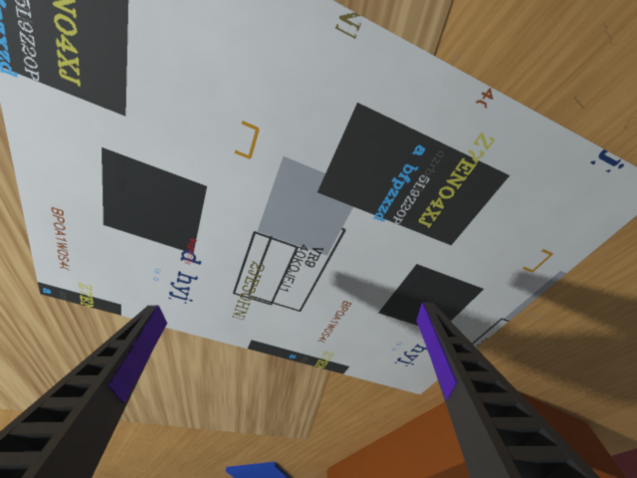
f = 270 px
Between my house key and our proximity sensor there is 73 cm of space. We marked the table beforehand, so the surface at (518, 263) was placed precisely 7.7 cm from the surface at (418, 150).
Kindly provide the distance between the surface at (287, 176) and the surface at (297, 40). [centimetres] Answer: ~4.4 cm
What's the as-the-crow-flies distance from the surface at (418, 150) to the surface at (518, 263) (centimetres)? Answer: 7.7 cm
